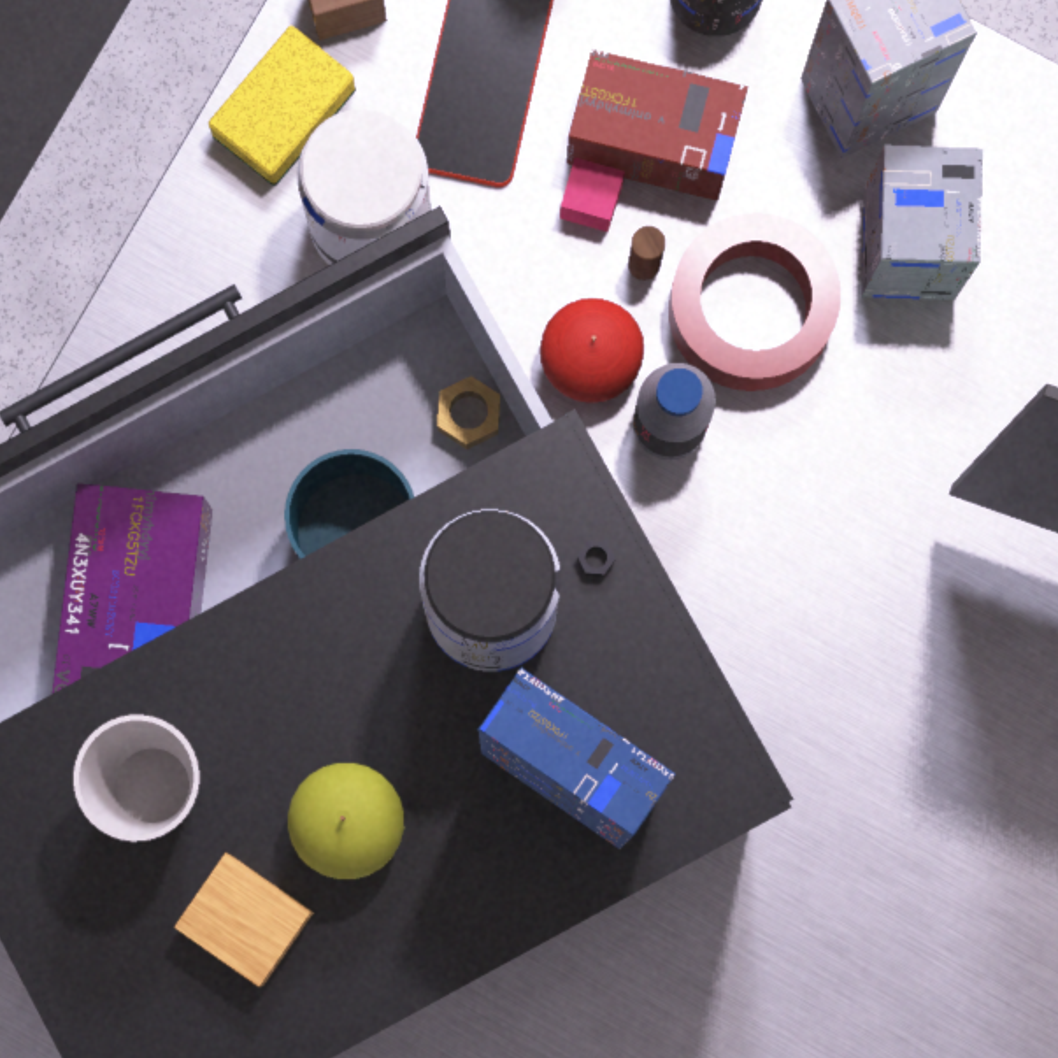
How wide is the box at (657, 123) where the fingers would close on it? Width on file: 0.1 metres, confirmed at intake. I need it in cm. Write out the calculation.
Physical size = 10.0 cm (given)
Answer: 10.0 cm
